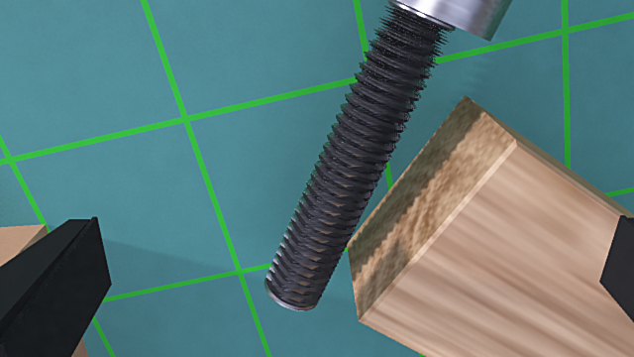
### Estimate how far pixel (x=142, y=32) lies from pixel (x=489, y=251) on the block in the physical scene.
~0.094 m

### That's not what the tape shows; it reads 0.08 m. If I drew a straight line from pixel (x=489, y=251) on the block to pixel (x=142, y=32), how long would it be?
It's 0.08 m, as stated.

